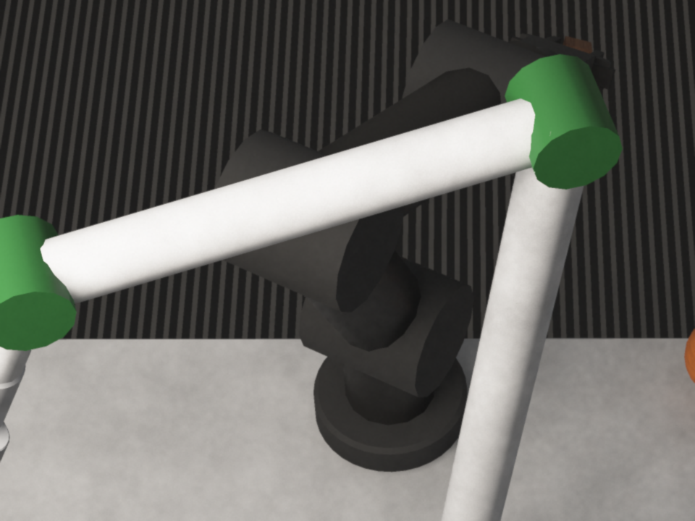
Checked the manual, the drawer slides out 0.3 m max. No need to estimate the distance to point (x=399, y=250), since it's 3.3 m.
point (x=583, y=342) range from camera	2.1 m
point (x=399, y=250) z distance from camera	3.3 m
